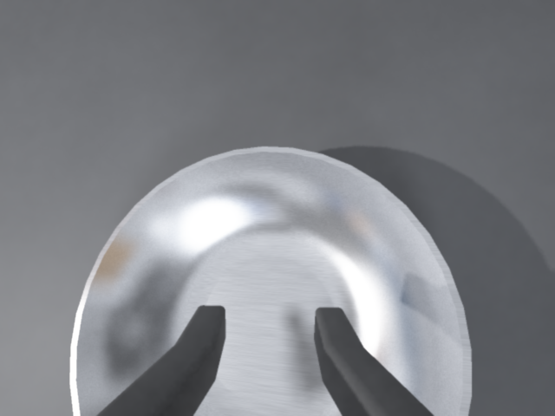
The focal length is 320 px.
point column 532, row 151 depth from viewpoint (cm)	18
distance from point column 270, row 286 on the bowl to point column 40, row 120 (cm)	25
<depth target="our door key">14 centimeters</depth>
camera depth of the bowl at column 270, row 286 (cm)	19
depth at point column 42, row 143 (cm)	27
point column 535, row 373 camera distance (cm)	15
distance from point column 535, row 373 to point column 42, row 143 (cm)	36
